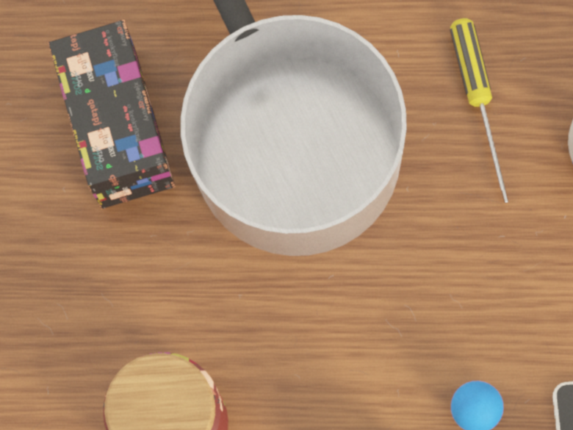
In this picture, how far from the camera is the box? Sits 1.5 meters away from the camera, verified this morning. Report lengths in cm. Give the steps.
Distance from the camera = 150.0 cm (as stated)
There's nothing to calculate: the depth is 150.0 cm.
